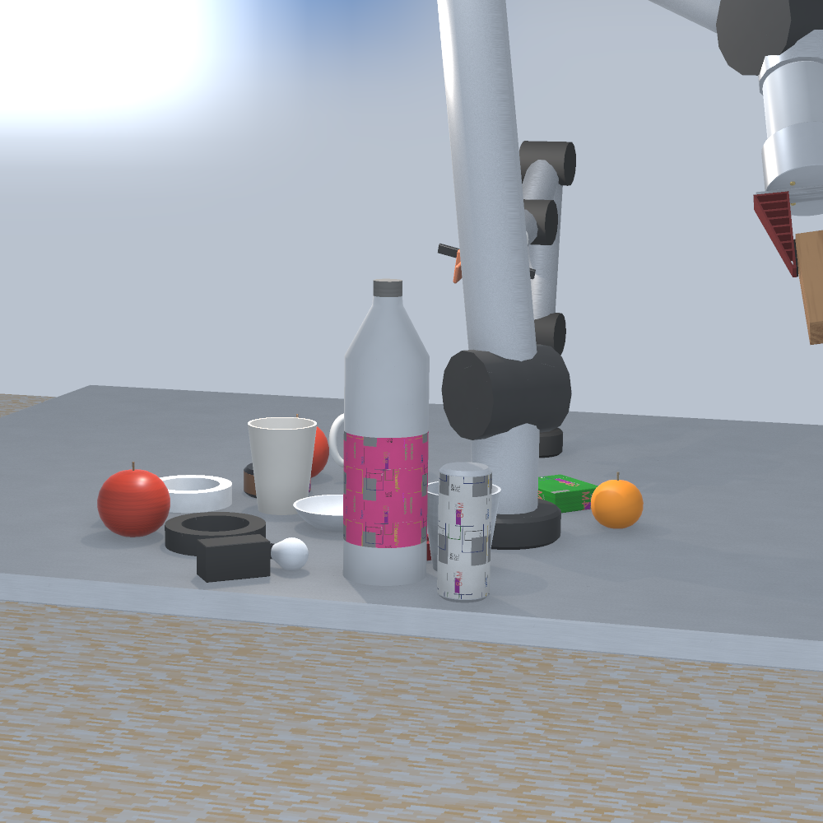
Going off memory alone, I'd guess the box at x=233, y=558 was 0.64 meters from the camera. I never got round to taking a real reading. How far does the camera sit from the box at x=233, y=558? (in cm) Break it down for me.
Real size: about 4.4 cm
Edge pixels: (231, 537), (235, 579)
Size in the image = sqrt((235 - 231)^2 + (579 - 537)^2) = 42 px
Focal length: about 1760 px
Distance = focal length * real size / size in the image = 1760 * 4.4 / 42 = 184.4 cm
